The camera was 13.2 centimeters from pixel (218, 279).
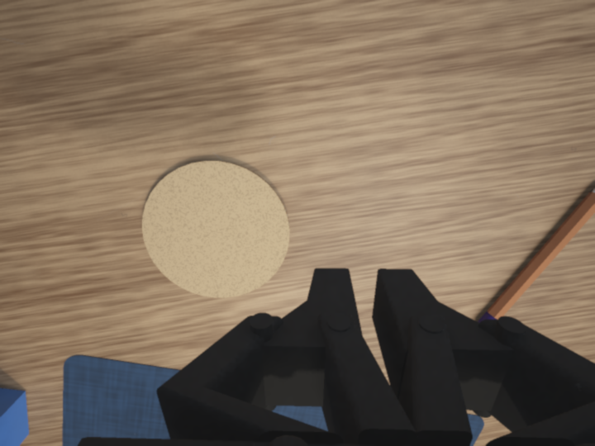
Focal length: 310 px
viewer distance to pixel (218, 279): 13.2 centimeters.
